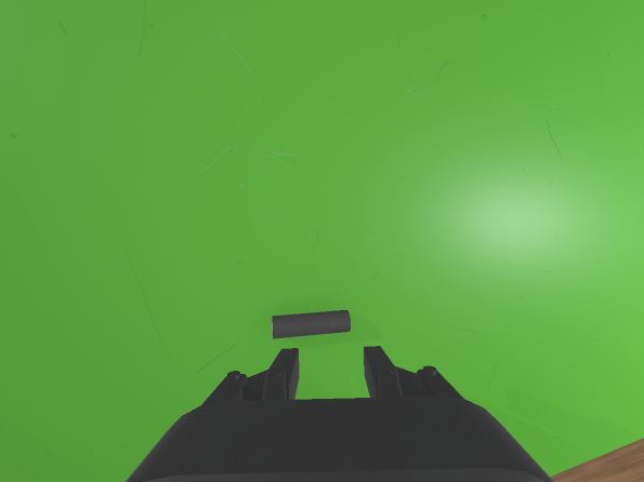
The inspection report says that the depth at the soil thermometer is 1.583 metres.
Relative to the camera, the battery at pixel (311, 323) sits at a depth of 0.193 metres.
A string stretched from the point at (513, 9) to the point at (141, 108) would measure 0.243 metres.
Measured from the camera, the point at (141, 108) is 0.17 metres away.
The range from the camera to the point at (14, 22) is 0.155 metres.
